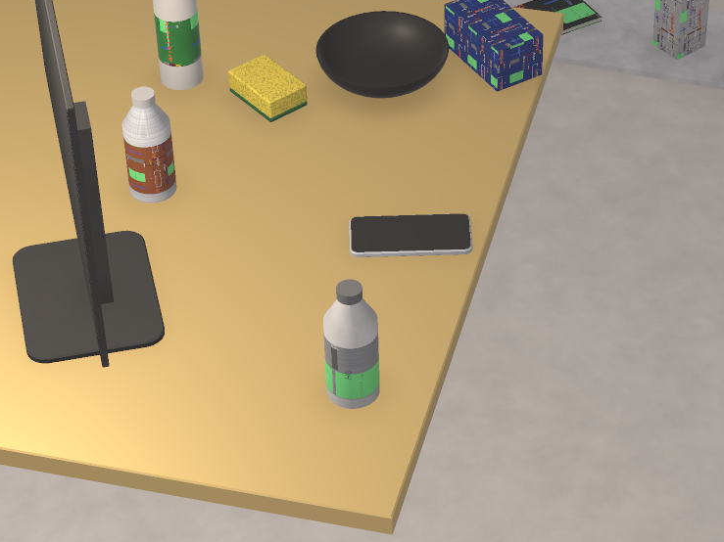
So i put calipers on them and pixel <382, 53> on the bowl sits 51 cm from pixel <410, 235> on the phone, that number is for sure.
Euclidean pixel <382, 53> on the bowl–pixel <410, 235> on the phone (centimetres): 51
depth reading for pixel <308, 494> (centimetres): 315
